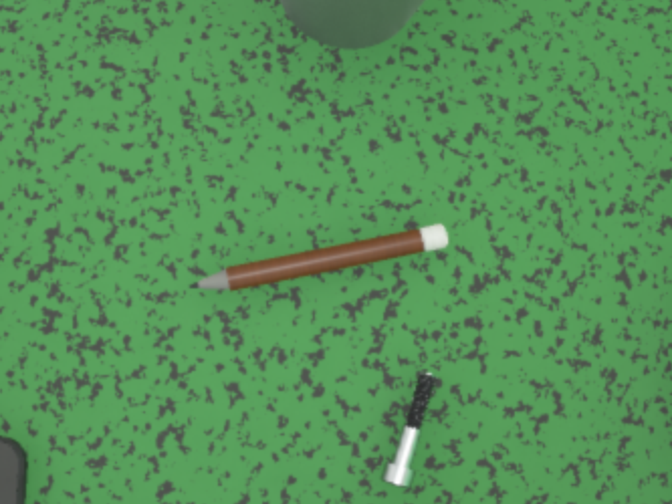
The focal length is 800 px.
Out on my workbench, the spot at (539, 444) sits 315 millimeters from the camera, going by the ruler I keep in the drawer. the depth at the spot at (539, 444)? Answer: The camera is 315 millimeters from the spot at (539, 444).
